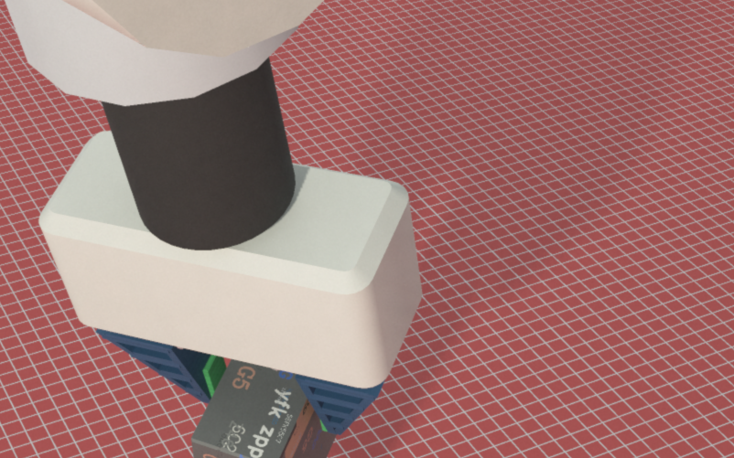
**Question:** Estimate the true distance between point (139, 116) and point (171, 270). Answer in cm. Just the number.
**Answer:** 6.6

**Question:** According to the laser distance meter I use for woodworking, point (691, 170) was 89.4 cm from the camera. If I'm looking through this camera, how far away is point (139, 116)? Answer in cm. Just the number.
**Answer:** 40.8

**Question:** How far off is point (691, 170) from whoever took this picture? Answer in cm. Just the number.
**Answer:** 89.4

